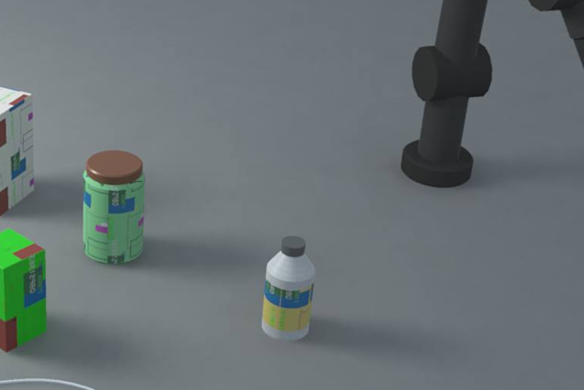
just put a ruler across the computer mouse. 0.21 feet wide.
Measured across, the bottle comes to 0.2 feet.
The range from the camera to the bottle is 4.8 feet.
